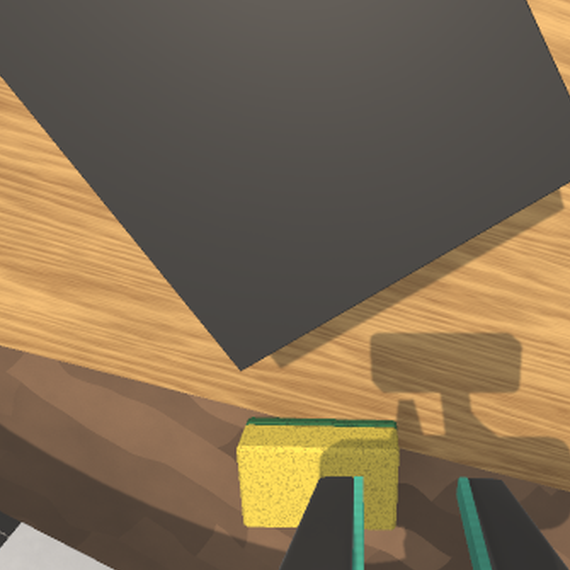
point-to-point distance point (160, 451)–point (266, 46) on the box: 9.5in.
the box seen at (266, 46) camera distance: 6.6in.
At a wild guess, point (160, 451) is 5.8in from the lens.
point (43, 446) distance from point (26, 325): 3.2in.
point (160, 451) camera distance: 12.2in.
